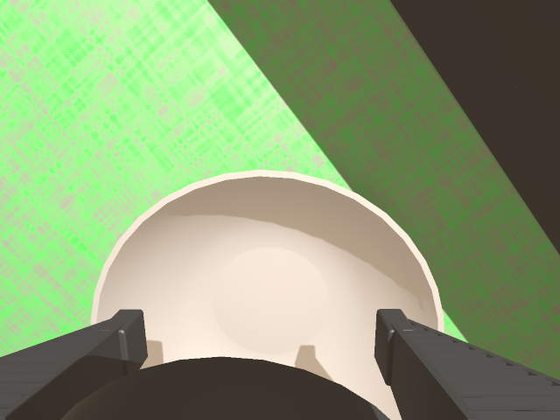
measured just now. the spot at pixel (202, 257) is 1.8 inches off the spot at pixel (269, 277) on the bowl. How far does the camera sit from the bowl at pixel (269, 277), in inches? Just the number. 8.4
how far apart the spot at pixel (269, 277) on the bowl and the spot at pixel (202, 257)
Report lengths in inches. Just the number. 1.8
